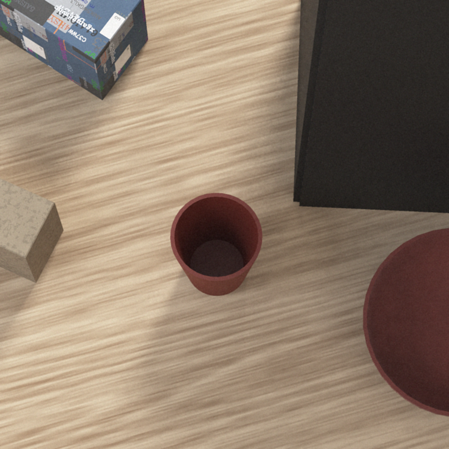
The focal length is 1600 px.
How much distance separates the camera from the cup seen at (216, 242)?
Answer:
1.24 m.
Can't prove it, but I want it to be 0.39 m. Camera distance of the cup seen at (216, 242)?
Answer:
1.24 m.
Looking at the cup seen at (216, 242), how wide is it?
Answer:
0.07 m.
